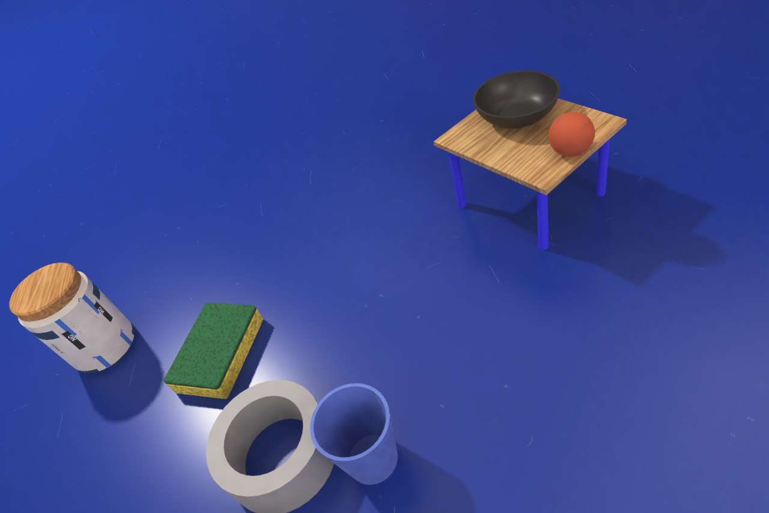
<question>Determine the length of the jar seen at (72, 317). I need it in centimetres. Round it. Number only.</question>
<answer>14</answer>
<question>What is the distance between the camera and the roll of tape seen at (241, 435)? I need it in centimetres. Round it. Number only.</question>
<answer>52</answer>
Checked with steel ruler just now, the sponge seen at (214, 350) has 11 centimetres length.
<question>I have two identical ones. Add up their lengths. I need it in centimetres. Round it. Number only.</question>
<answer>22</answer>
